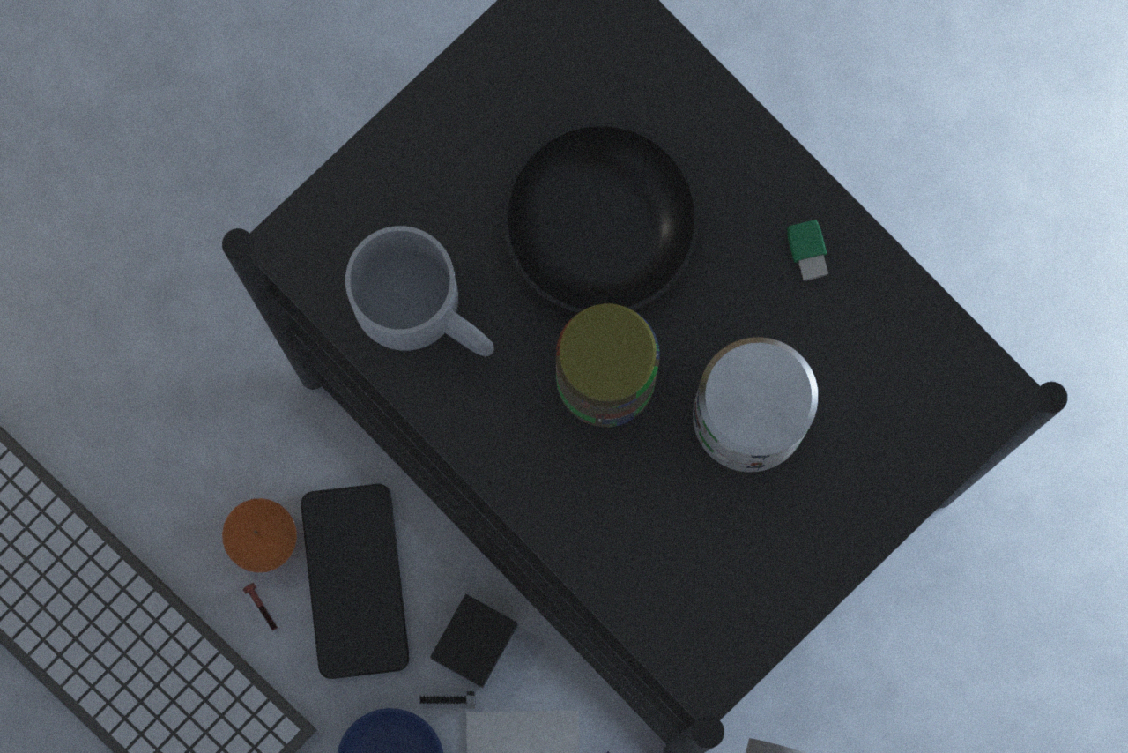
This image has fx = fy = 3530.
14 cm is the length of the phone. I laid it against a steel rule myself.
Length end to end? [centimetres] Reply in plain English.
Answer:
14 cm end to end.
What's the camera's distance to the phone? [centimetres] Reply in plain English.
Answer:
Depth: 263 cm.
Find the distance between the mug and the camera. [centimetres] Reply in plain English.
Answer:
204 cm.
